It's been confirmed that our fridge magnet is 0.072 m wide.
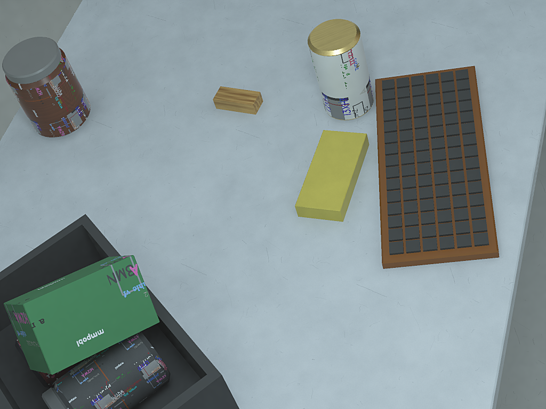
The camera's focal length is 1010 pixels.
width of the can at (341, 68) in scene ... 0.06 m
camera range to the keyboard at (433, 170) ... 1.22 m
